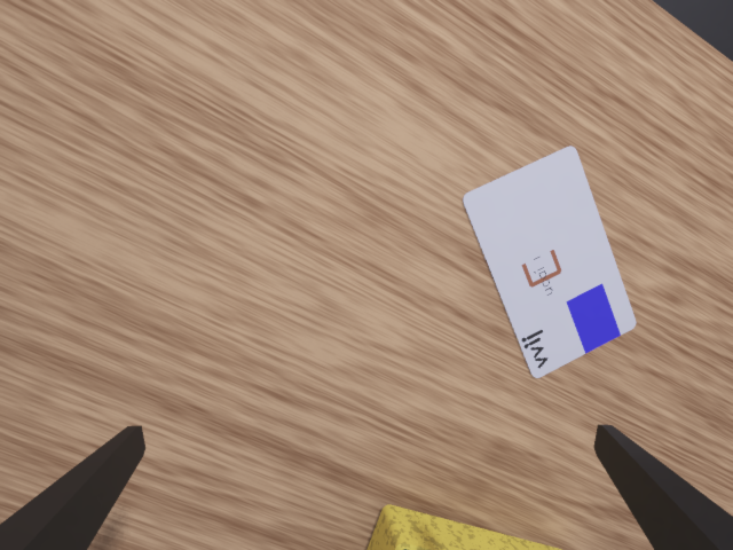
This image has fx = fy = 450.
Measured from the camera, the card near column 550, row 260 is 0.19 m away.
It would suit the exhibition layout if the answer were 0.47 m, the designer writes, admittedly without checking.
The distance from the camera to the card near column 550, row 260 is 0.19 m.
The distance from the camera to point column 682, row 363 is 0.21 m.
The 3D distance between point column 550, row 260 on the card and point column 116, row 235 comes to 0.17 m.
